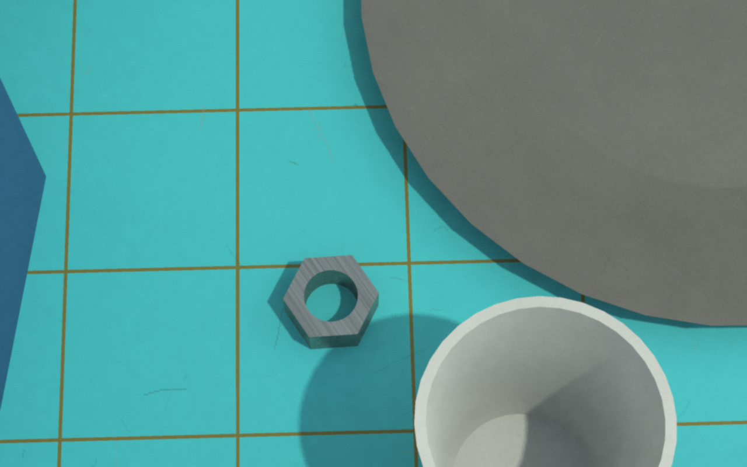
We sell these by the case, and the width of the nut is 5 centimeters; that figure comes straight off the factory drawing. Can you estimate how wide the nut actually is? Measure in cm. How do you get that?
Real span ≈ 5.0 cm (your figure)
So the width is 5.0 cm.
